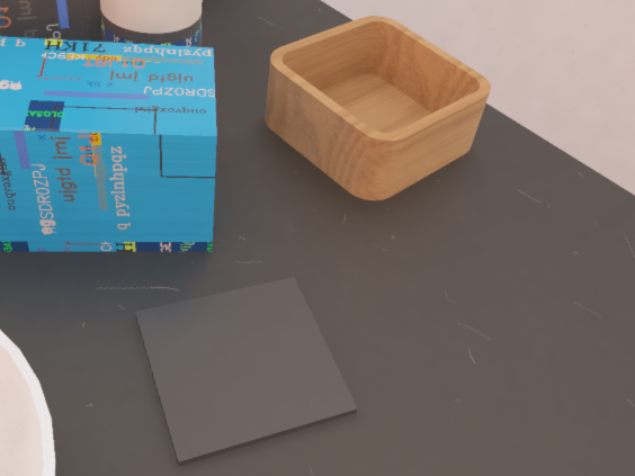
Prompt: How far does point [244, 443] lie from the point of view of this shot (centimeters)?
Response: 28.6

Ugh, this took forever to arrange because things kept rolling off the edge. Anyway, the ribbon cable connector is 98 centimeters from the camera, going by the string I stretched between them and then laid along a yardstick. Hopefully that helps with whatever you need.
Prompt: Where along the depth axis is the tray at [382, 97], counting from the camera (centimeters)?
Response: 46.1

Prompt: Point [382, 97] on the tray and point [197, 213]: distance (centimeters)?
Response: 17.4

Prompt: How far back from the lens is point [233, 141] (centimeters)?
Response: 41.7

